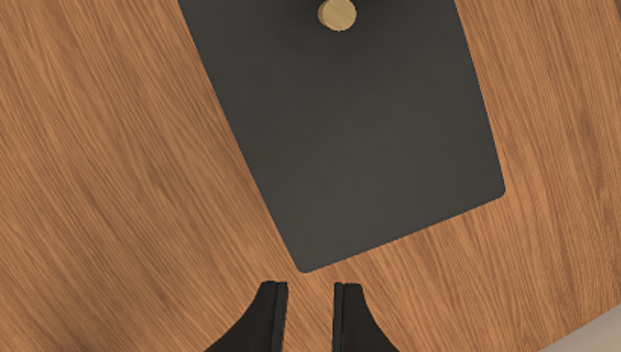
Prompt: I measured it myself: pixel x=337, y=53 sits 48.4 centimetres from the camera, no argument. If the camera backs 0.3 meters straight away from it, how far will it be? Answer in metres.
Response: 0.784 meters.

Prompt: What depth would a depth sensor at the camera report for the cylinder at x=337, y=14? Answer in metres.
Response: Around 0.394 meters.

